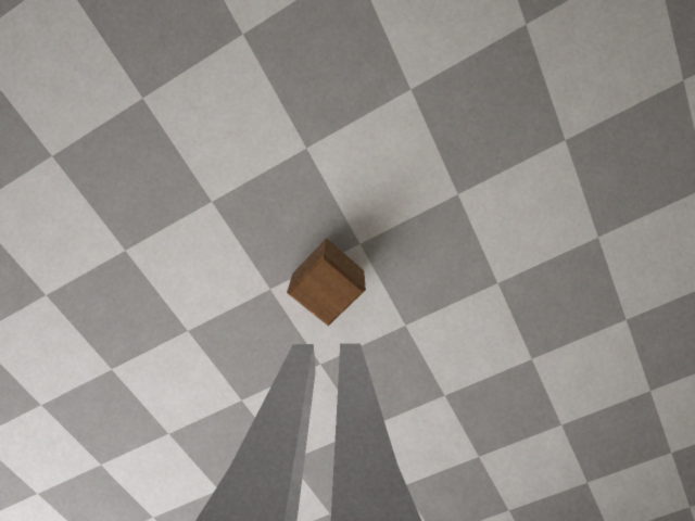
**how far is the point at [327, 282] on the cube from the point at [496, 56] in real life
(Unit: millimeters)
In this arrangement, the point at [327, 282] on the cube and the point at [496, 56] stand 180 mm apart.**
According to the information above, 180 mm.

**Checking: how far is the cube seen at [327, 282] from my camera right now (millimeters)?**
That's 281 mm.

